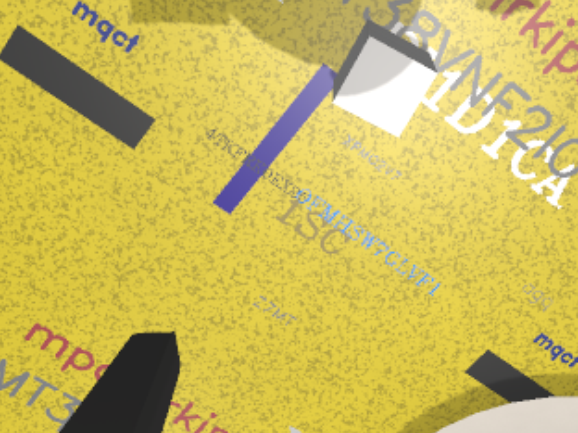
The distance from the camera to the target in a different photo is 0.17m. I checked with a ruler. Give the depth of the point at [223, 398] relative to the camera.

about 0.405m

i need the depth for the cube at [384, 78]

about 0.295m

